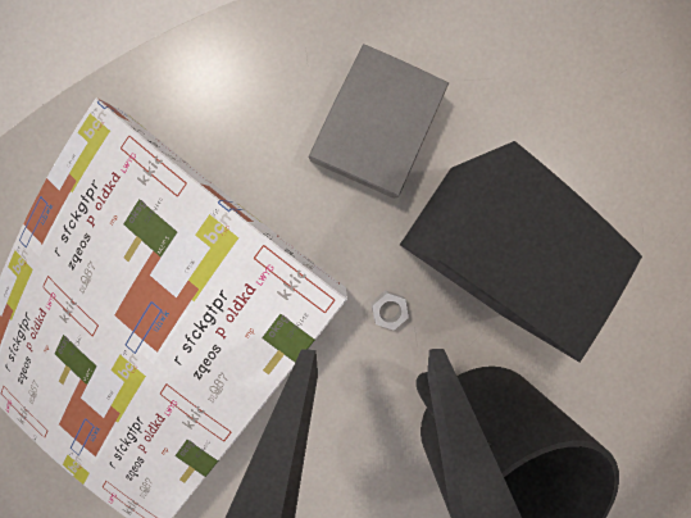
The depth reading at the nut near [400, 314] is 0.235 meters.
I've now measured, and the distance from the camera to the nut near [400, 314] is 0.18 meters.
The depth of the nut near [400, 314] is 0.18 meters.
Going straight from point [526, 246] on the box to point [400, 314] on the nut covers 0.078 meters.
